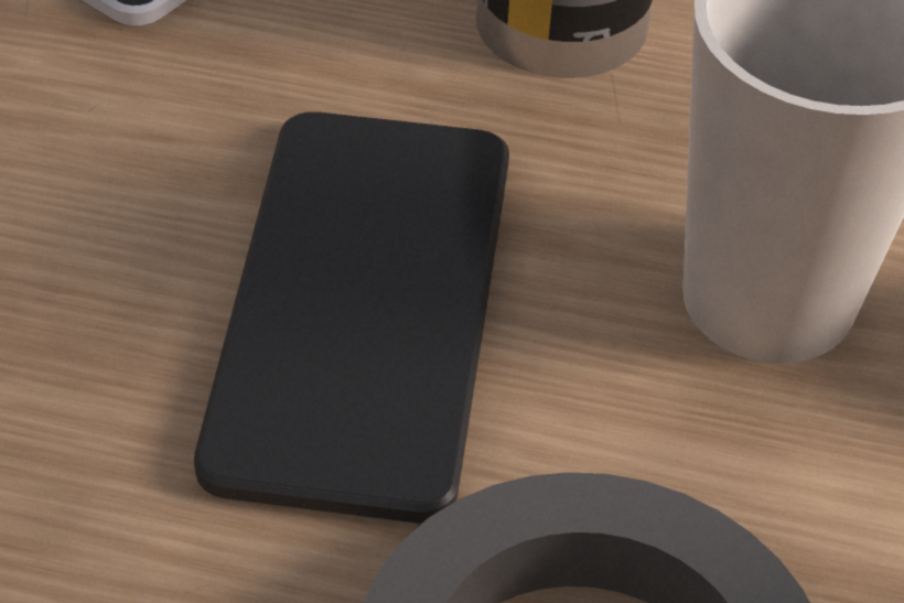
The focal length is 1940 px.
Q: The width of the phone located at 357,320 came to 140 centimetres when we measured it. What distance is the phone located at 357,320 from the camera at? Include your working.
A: 140 centimetres can't be right, so I'll go by the picture.
Real size ≈ 7.0 cm
Endpoints: (236, 296), (481, 333)
Size in the image = sqrt((481 - 236)^2 + (333 - 296)^2) = 248 px
Depth = focal length * real size / size in the image = 1940 * 7.0 / 248 = 54.8 cm
